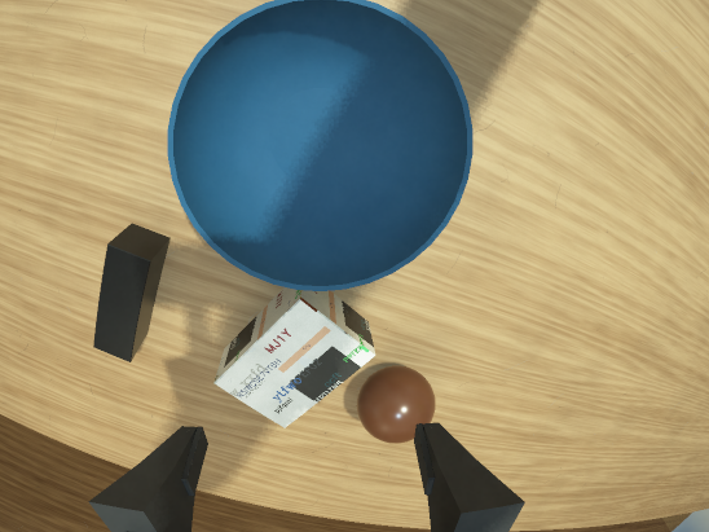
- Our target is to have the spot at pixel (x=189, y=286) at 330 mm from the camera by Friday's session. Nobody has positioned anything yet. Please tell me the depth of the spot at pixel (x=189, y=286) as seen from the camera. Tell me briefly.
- Approximately 265 mm.
